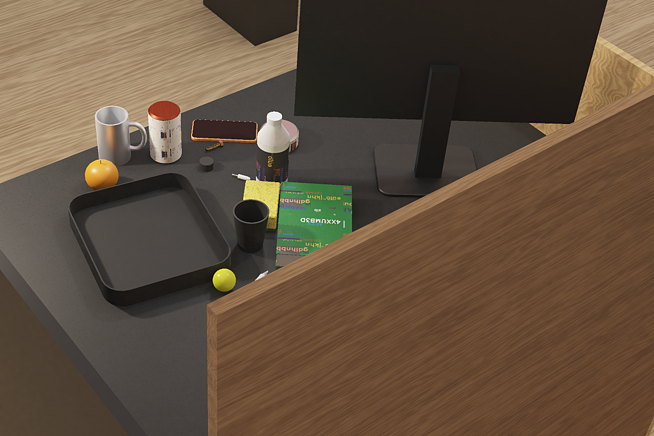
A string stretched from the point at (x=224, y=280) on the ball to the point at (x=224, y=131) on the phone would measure 0.5 metres.
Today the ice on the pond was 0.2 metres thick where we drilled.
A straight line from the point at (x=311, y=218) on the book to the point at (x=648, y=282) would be 0.6 metres long.
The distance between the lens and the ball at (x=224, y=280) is 2 metres.
